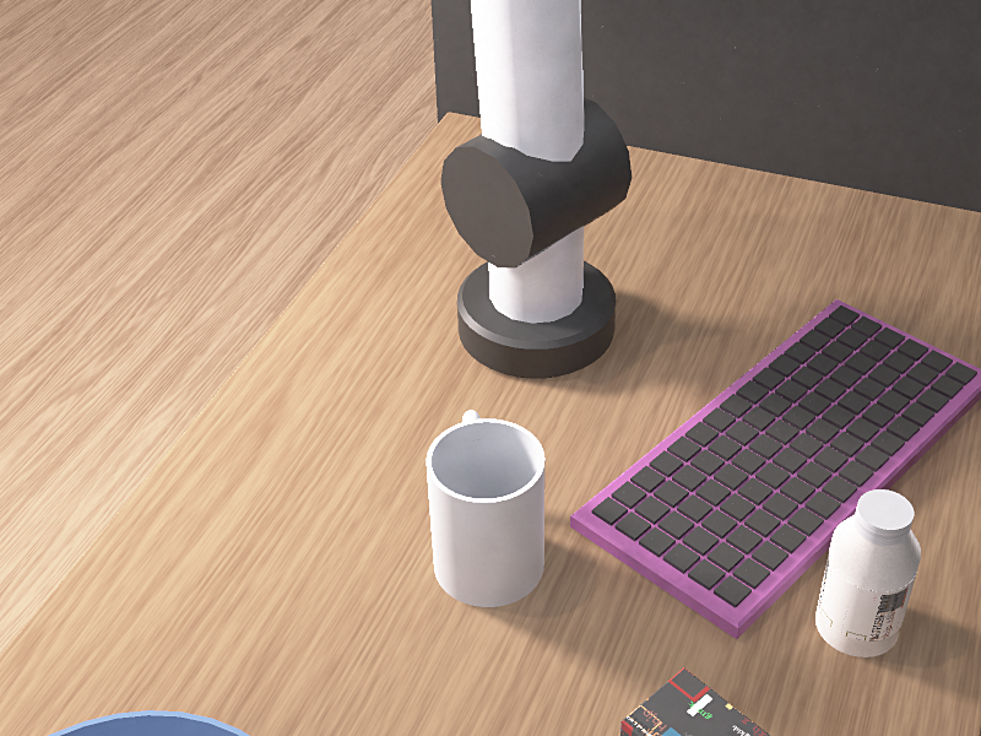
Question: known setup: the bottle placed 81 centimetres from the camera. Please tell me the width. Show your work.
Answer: Distance from the camera: about 81.0 cm (given)
Edge pixels: (827, 562), (913, 583)
Span in the image = sqrt((913 - 827)^2 + (583 - 562)^2) = 89 px
Focal length: about 1340 px
Actual span = distance from the camera * span in the image / focal length = 81.0 * 89 / 1340 = 5.4 cm
